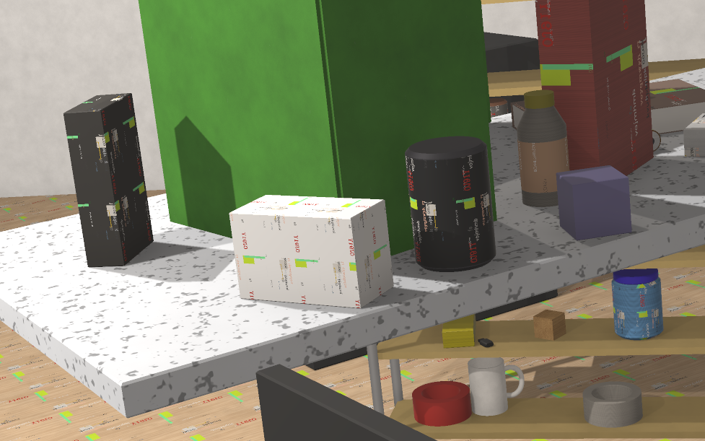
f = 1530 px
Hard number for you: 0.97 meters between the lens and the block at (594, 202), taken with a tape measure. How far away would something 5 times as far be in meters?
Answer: It works out to 4.85 meters.
